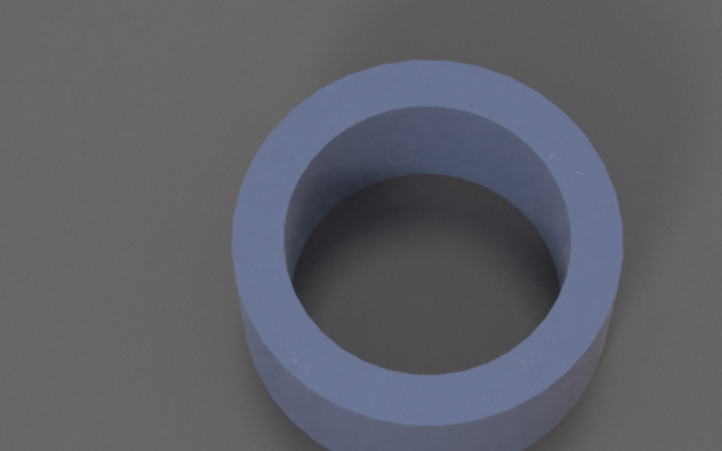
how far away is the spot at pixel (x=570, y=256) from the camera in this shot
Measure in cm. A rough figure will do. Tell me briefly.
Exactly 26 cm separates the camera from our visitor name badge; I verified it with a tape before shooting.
About 68 cm.
